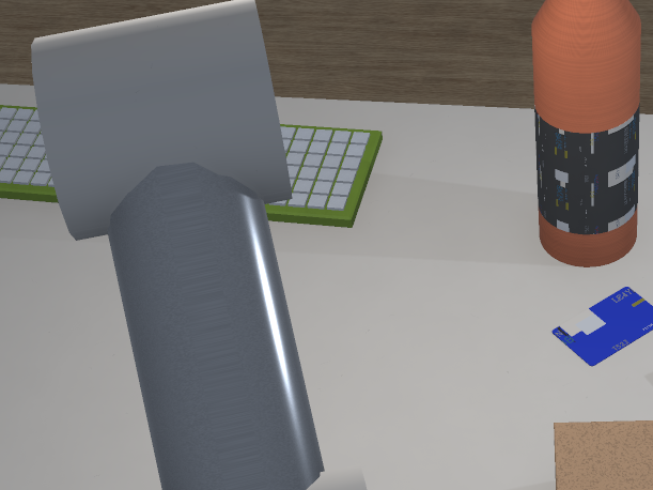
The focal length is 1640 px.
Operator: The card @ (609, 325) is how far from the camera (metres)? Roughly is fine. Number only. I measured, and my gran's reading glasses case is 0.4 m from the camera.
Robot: 1.4
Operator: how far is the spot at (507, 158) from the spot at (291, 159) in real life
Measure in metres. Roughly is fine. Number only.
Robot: 0.2
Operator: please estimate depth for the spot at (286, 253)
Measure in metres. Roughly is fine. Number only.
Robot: 1.5
